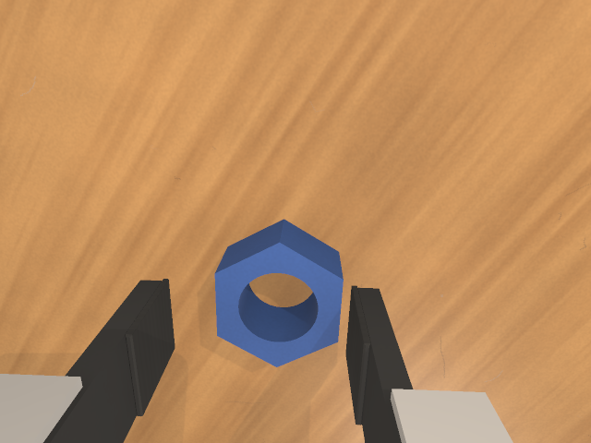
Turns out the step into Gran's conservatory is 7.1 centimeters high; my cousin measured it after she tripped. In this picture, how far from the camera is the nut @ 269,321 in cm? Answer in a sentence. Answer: Relative to the camera, the nut @ 269,321 sits at a depth of 11.5 centimeters.
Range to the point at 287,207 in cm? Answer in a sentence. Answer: Relative to the camera, the point at 287,207 sits at a depth of 11.2 centimeters.
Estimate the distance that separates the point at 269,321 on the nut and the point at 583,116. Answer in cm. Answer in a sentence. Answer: Going straight from the point at 269,321 on the nut to the point at 583,116 covers 9.7 centimeters.
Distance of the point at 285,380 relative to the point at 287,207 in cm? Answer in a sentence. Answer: Measured in 3D, the distance from the point at 287,207 to the point at 285,380 is 6 centimeters.
